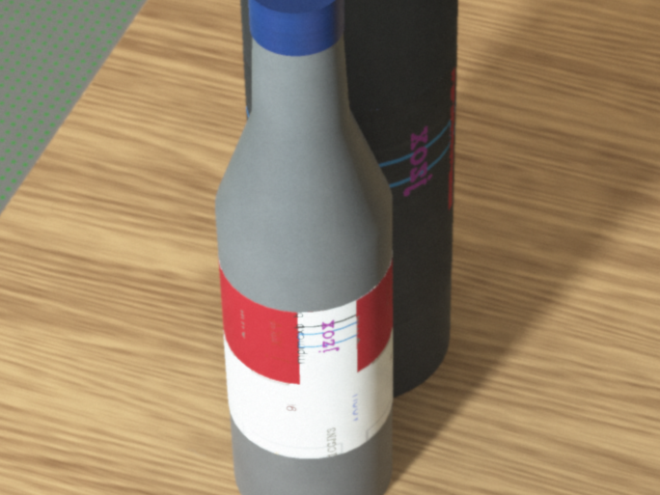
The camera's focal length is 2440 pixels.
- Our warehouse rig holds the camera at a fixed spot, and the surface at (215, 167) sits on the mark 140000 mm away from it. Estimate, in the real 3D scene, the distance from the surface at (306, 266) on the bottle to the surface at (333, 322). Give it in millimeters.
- Somewhere around 30 mm.
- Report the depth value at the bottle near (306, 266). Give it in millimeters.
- Estimated at 805 mm.
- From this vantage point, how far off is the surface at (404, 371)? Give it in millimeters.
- Depth: 939 mm.
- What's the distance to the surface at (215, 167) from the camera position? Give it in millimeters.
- 140000 mm can't be right. It looks like about 1043 mm.
